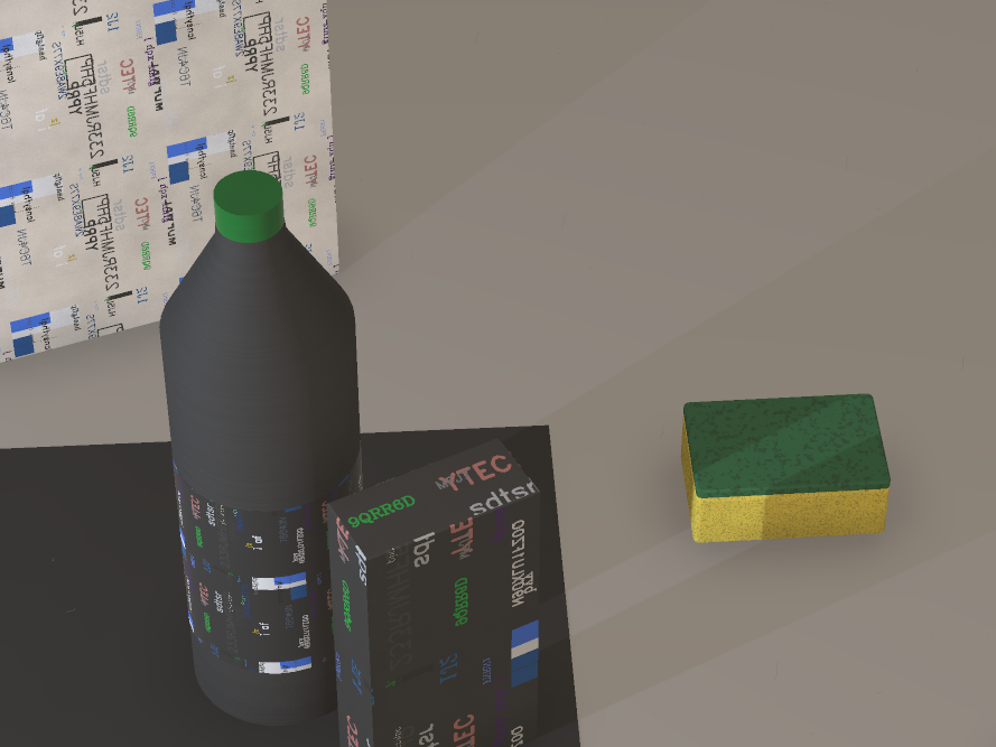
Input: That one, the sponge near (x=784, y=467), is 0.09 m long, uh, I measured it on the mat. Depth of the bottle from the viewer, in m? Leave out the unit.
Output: 1.21
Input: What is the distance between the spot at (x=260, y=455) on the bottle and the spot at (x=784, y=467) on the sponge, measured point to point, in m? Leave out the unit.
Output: 0.28
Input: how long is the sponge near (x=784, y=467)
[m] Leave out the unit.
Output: 0.09
